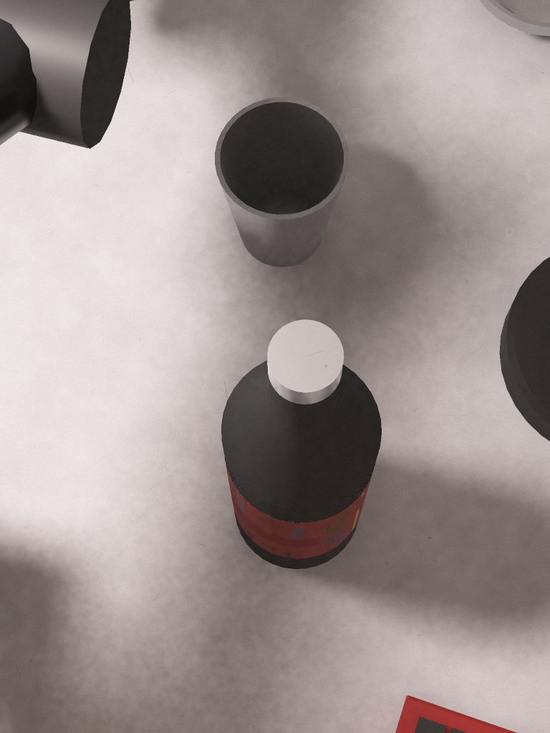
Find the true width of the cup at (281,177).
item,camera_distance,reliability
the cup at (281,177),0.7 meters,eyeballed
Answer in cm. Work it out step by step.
Distance ~ 76.6 cm
Endpoints: (215, 155), (335, 201)
Size in the image = sqrt((335 - 215)**2 + (201 - 155)**2) = 129 px
Focal length ~ 1340 px
Actual size = distance * size in the image / focal length = 76.6 * 129 / 1340 = 7.4 cm
